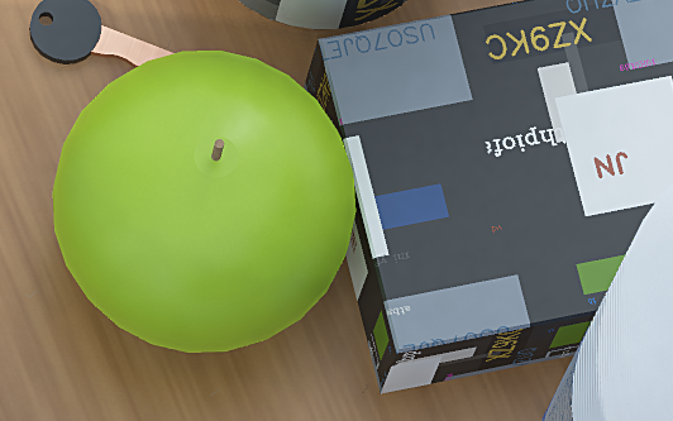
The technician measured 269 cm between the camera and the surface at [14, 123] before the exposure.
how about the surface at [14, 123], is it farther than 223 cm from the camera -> Yep.
